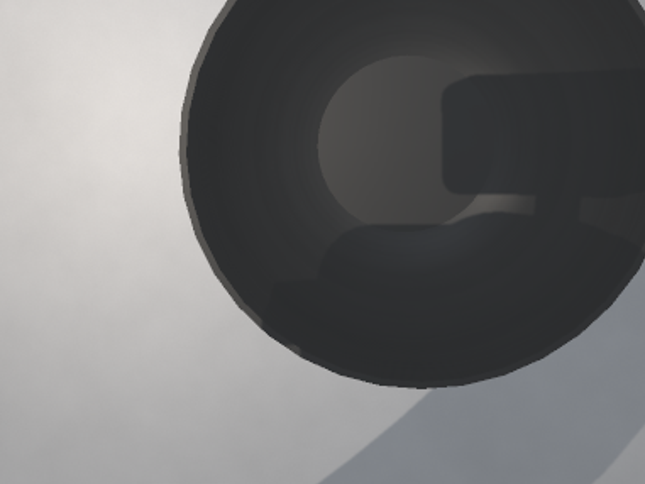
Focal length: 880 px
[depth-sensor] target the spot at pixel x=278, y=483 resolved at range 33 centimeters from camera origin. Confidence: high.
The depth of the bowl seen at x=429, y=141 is 31 centimeters.
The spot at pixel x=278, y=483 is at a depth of 33 centimeters.
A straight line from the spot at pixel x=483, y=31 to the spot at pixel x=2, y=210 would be 18 centimeters long.
